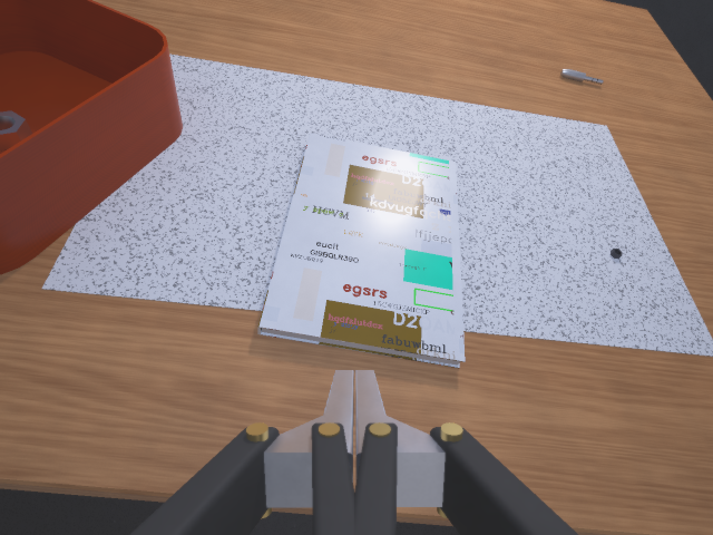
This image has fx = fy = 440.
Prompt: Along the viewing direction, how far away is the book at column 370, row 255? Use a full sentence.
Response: The book at column 370, row 255 has a depth from the camera of 38.9cm.

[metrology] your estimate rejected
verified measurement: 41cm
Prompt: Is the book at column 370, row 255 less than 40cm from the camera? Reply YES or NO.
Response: NO

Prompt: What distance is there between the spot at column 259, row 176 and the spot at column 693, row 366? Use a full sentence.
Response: The 3D distance between the spot at column 259, row 176 and the spot at column 693, row 366 comes to 46.2cm.

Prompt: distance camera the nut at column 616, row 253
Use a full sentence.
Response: The nut at column 616, row 253 sits 48.5cm from the camera.

